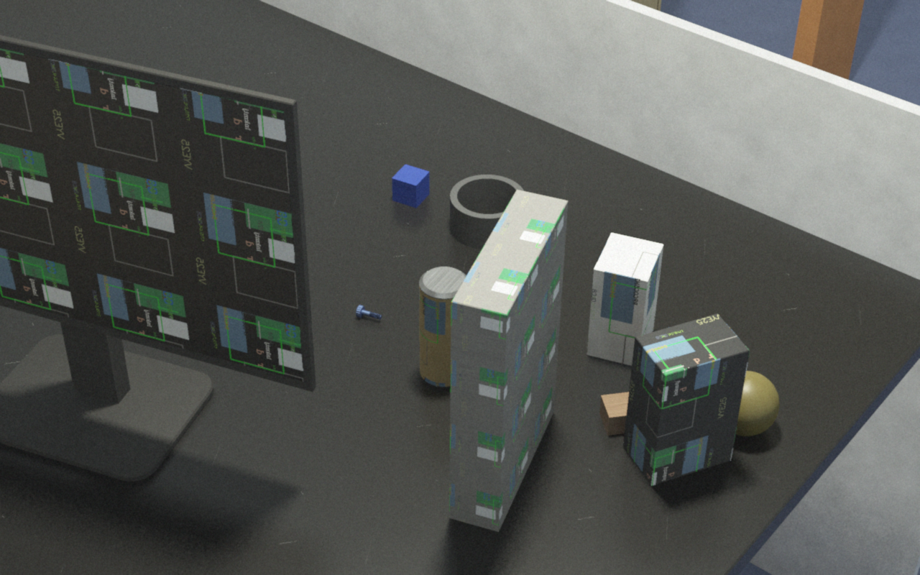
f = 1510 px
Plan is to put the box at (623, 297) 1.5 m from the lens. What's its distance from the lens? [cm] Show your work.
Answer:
Real size ≈ 7.5 cm
Edge pixels: (591, 295), (655, 303)
Size in pixels = sqrt((655 - 591)^2 + (303 - 295)^2) = 64 px
Distance from the camera = focal length * real size / size in pixels = 1510 * 7.5 / 64 = 177.0 cm
